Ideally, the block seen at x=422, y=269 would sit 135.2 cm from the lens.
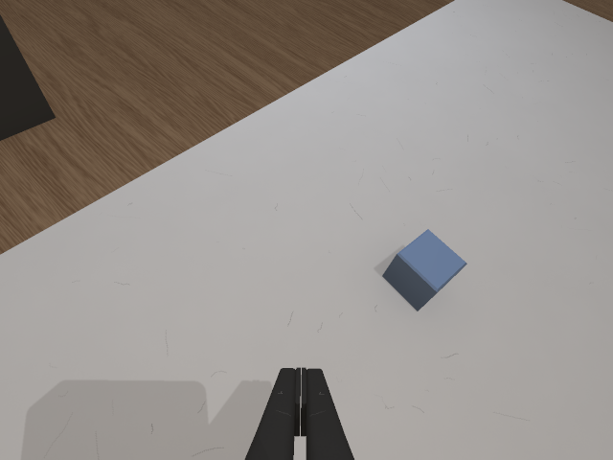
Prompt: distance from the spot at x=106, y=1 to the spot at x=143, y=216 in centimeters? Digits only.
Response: 239.2

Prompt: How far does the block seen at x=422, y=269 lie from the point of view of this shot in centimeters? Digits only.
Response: 22.2

